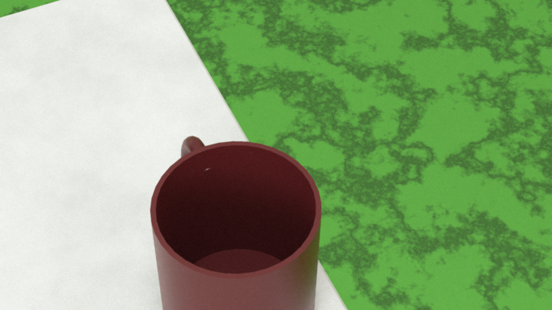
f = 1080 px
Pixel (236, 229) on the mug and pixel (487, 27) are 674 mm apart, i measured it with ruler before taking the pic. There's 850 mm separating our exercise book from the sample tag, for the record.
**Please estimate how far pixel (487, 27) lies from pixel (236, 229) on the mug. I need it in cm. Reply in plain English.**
67.4cm, going by the figure you gave.

